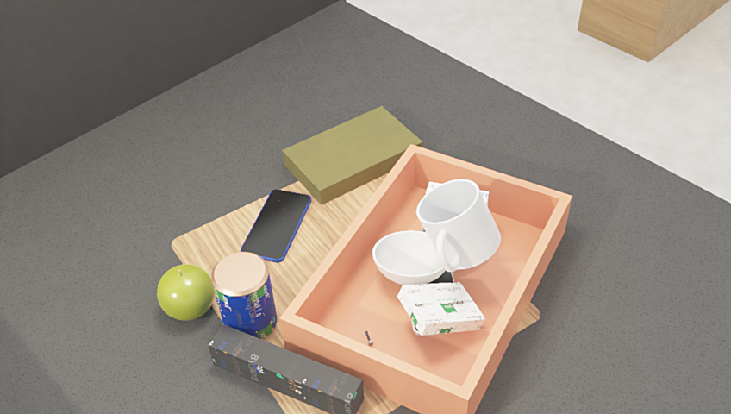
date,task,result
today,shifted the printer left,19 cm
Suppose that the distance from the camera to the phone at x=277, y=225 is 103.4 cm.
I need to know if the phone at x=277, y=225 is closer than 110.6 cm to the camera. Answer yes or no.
Yes

